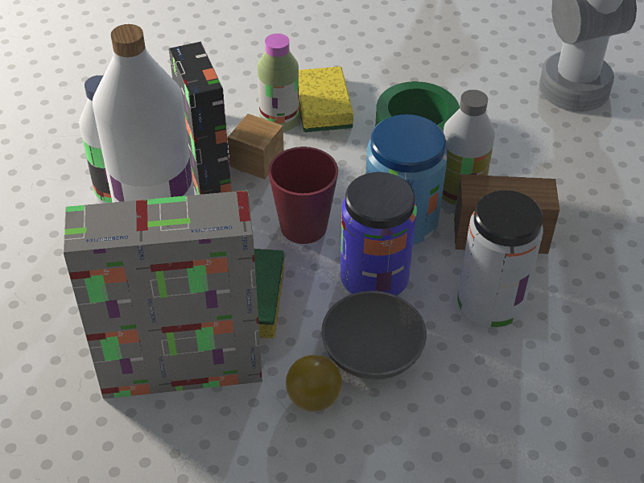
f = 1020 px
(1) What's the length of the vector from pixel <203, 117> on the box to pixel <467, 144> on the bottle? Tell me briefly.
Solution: About 29.6 centimeters, straight-line.
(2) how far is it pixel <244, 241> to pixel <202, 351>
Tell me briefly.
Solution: I get 16.2 centimeters.
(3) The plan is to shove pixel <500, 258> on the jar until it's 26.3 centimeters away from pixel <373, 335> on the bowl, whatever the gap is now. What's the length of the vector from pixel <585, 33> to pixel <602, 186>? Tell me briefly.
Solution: It's about 19 centimeters.
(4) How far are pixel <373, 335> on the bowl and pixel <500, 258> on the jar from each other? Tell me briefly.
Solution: 16.8 centimeters
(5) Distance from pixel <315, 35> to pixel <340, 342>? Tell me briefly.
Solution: Approximately 54.9 centimeters.
